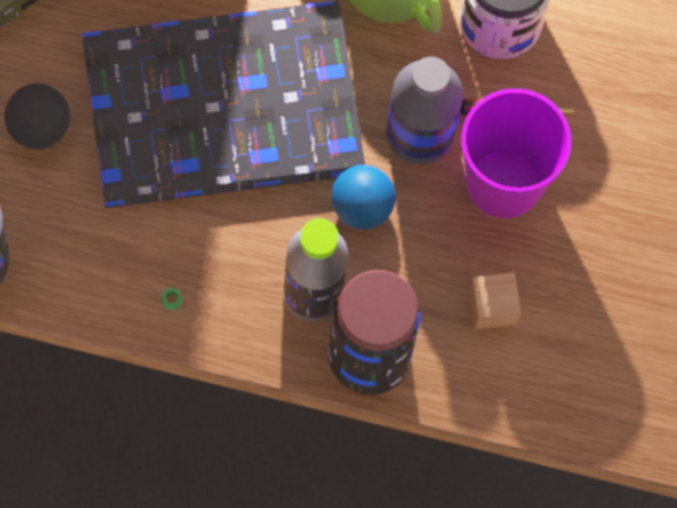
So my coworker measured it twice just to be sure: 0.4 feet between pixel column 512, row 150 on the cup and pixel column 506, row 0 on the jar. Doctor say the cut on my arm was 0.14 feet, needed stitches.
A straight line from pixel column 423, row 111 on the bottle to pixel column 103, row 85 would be 0.8 feet long.
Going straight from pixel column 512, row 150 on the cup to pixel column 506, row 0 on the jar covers 0.4 feet.
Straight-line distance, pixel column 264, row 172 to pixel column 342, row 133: 0.2 feet.
